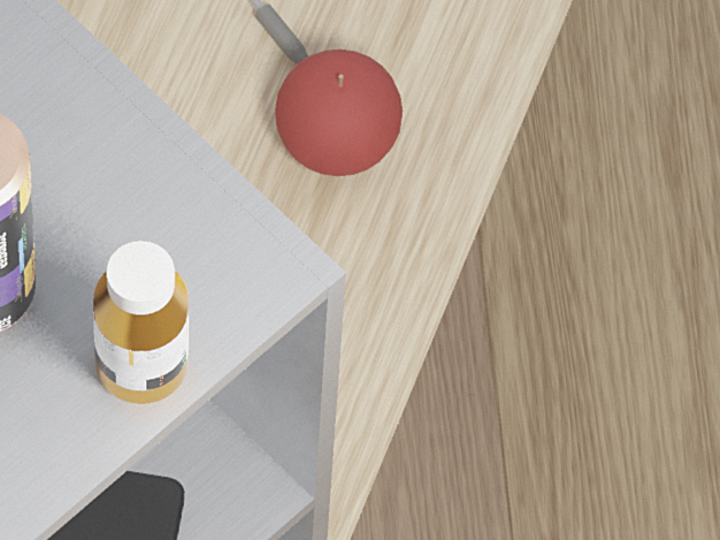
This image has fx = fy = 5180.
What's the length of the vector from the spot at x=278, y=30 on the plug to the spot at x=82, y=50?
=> About 0.58 metres.
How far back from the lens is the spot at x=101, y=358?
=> Estimated at 2.36 metres.
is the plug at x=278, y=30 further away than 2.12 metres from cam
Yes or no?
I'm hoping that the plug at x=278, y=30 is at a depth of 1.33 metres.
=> Yes.
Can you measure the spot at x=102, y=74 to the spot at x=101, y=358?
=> approx 0.16 metres
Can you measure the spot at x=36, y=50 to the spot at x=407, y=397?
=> Looks like 0.54 metres.
